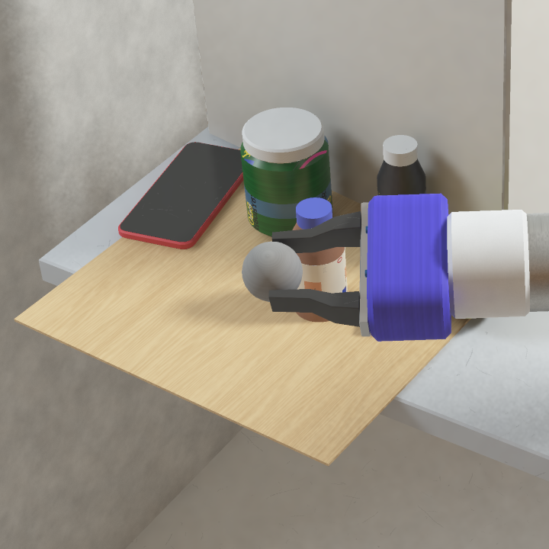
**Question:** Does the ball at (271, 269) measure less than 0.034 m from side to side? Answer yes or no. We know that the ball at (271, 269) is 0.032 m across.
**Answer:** Yes.

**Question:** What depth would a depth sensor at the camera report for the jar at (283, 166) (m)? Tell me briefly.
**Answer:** It's 1.163 m away.

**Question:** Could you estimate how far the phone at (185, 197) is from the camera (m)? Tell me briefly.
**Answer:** That's 1.24 m.

